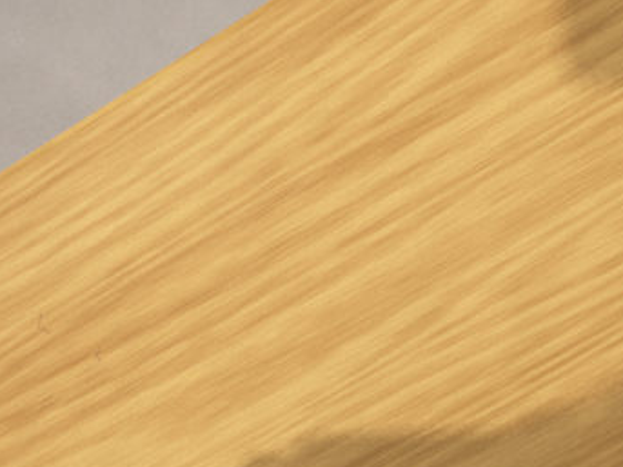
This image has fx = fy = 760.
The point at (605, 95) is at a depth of 15.3 centimetres.
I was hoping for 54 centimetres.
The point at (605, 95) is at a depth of 15.3 centimetres.
